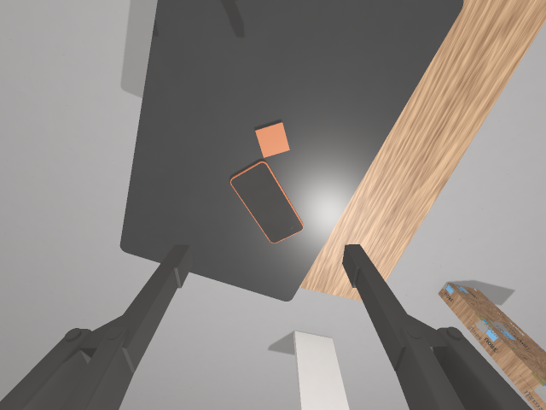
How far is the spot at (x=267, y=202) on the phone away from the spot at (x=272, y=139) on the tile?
Approximately 4.4 inches
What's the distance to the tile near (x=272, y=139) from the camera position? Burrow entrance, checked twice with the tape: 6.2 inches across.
Approximately 15.1 inches
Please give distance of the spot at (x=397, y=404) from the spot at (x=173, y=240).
Approximately 105.8 inches
